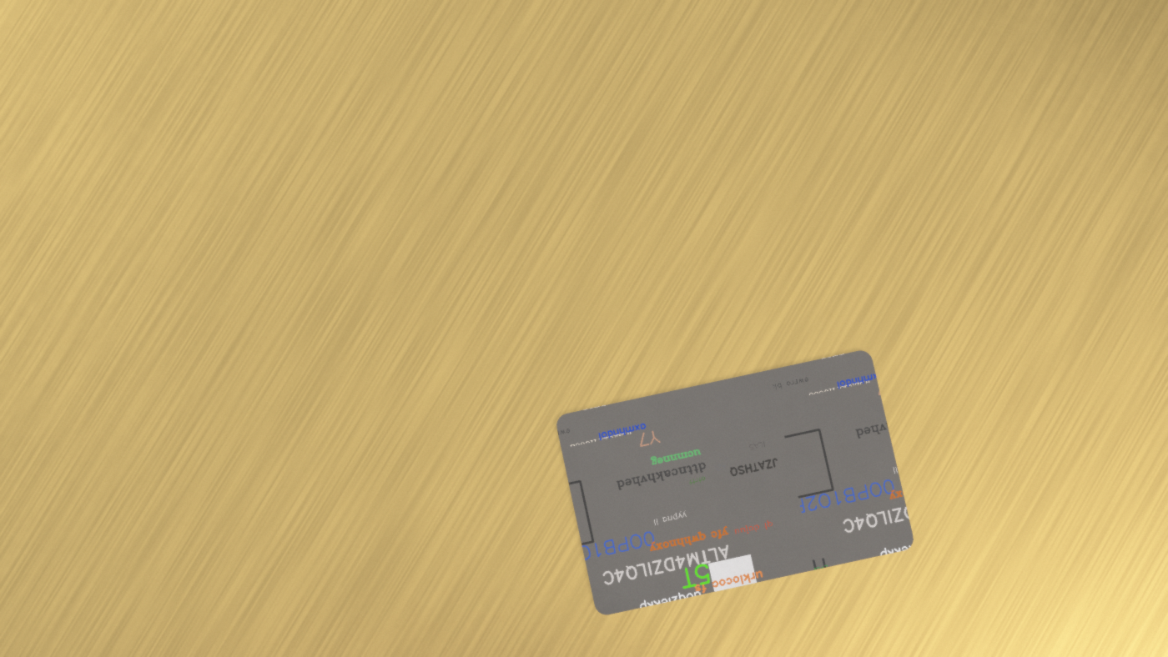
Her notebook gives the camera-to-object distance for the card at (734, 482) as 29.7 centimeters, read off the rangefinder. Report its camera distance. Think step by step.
Depth: about 29.7 cm (your figure)
No estimate is needed, so the answer is 29.7 cm.
